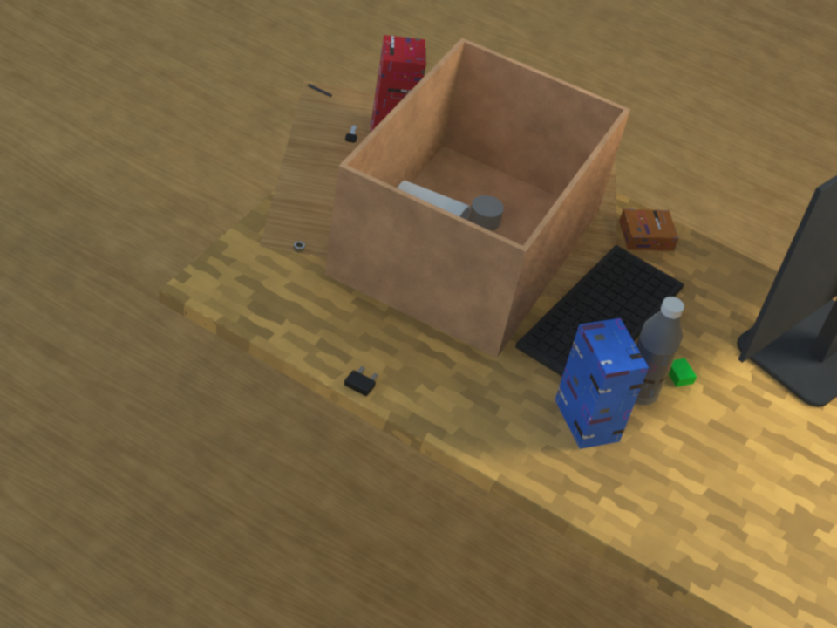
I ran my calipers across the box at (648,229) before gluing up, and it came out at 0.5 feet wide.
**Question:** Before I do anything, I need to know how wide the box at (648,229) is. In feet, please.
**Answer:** 0.5 feet.

